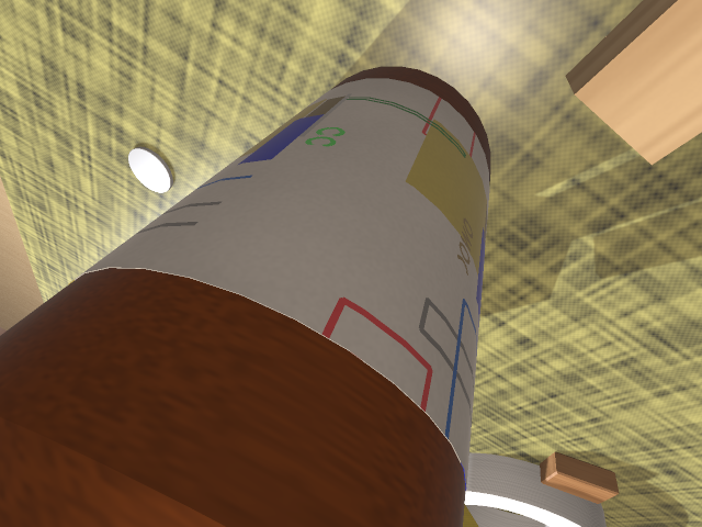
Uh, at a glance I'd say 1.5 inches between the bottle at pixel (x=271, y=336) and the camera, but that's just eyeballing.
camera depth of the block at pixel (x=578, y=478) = 7.6 inches.
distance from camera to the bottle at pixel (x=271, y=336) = 1.2 inches.
